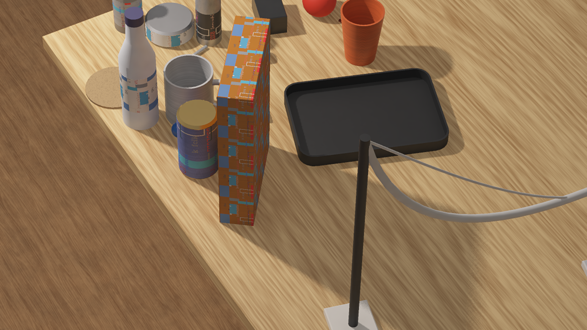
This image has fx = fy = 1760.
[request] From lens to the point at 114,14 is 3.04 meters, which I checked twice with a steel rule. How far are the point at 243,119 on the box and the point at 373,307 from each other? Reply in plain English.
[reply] The distance from the point at 243,119 on the box to the point at 373,307 is 0.35 meters.
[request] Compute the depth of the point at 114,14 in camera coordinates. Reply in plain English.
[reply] The z-distance from the camera to the point at 114,14 is 3.04 meters.
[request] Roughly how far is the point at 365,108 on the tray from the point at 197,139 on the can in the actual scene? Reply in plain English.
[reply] In the real scene, the point at 365,108 on the tray and the point at 197,139 on the can are separated by 0.33 meters, point to point.
